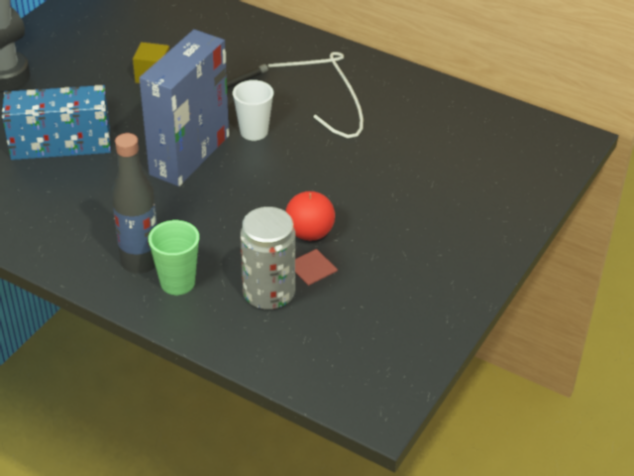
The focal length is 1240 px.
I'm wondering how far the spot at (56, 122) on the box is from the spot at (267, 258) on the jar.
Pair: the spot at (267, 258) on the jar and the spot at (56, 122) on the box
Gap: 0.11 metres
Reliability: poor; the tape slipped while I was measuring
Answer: Just about 0.49 metres.
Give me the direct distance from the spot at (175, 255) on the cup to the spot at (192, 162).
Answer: ~0.3 metres
